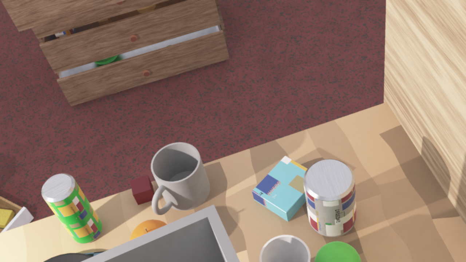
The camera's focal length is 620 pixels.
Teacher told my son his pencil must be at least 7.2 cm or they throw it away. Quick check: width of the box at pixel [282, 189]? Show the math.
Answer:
Depth ≈ 100.1 cm
Edge pixels: (268, 208), (304, 167)
Span in pixels = √((304 − 268)² + (208 − 167)²) = 55 px
True span = depth × span in pixels / focal length = 100.1 × 55 / 620 = 8.9 cm
